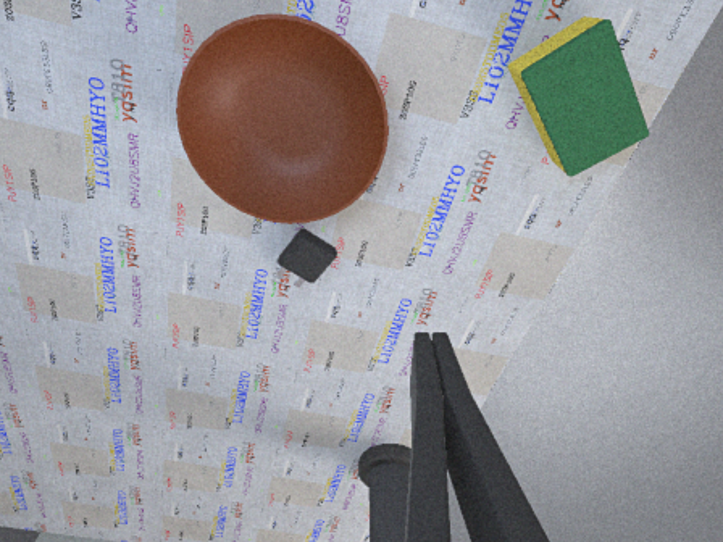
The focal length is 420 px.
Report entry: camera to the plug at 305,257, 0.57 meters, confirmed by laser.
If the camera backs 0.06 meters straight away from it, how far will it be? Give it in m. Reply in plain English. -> It works out to 0.63 meters.
